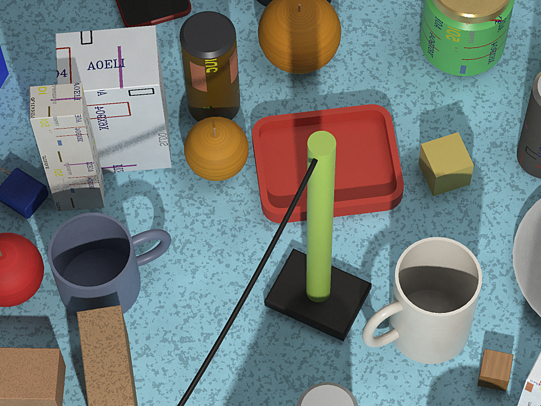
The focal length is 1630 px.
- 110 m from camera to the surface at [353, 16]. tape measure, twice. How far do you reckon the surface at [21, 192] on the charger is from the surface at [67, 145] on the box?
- 0.12 m
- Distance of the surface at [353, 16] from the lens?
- I think there's been a mix-up: it looks like 1.69 m, not 110 m.
